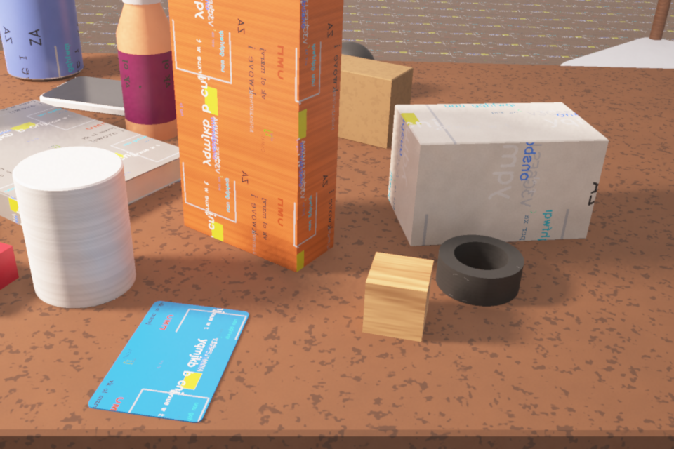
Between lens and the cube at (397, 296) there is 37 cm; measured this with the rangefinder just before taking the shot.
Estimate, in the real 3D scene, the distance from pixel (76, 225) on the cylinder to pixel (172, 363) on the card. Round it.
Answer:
Approximately 9 cm
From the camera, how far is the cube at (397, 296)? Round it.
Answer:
37 cm
